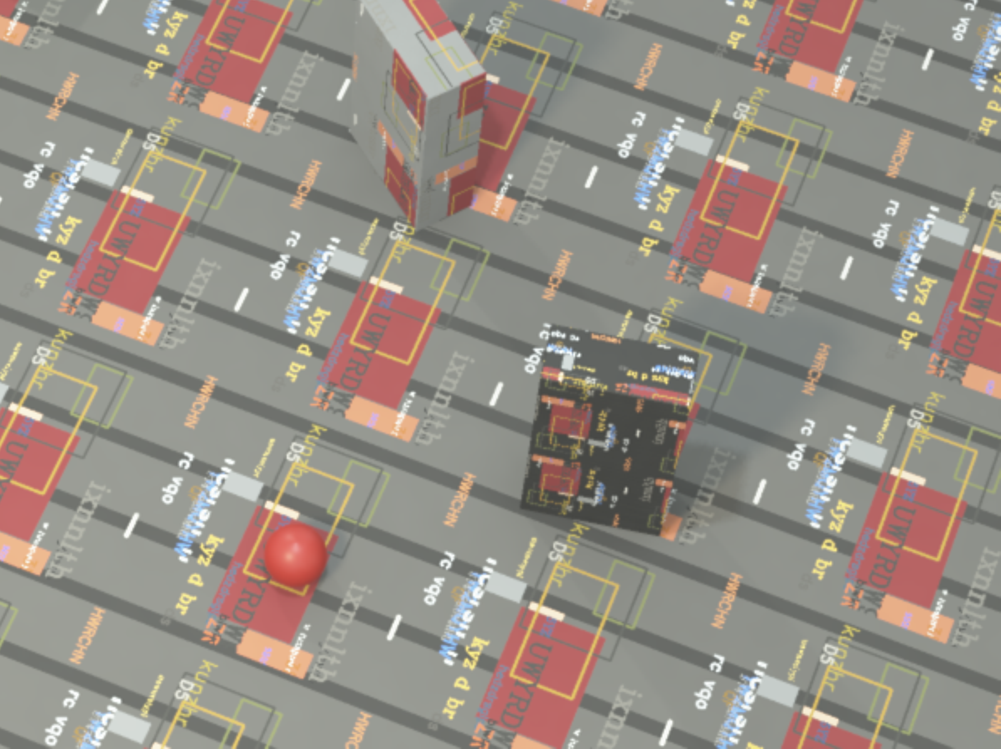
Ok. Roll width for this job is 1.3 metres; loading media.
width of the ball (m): 0.04
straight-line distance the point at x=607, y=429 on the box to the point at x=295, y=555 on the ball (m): 0.21
